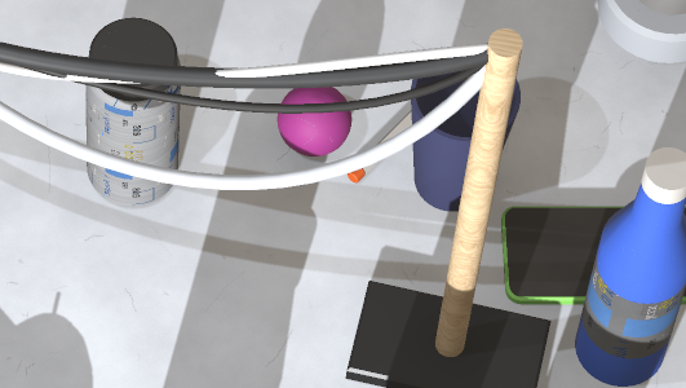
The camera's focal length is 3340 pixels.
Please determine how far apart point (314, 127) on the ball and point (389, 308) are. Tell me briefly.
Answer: Measured in 3D, the distance from point (314, 127) on the ball to point (389, 308) is 0.13 metres.
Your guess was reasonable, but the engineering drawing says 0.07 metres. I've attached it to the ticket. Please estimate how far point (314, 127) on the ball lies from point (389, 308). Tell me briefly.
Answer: As the crow flies, point (314, 127) on the ball to point (389, 308) is 0.07 metres.
